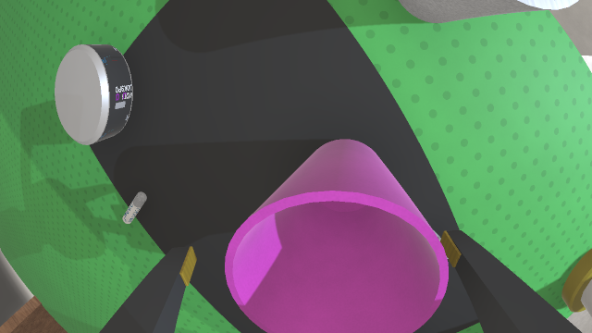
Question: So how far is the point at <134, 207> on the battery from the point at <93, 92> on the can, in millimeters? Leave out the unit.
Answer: 110

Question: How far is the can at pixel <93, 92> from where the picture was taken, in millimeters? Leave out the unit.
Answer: 157

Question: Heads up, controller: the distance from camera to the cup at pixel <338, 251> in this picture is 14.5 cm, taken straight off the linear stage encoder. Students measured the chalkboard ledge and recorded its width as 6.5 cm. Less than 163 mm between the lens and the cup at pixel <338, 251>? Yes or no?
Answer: yes

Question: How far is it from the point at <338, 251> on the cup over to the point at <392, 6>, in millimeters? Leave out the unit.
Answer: 149

